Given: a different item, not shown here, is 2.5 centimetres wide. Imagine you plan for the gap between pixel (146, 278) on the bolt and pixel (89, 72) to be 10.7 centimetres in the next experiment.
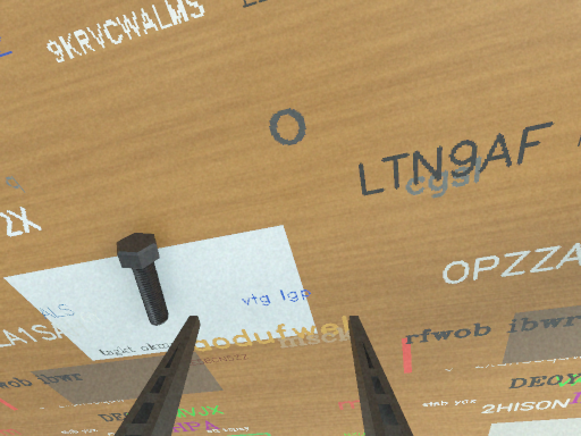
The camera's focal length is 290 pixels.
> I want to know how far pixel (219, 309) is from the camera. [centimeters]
19.5 centimetres
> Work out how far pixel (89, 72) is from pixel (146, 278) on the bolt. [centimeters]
10.4 centimetres
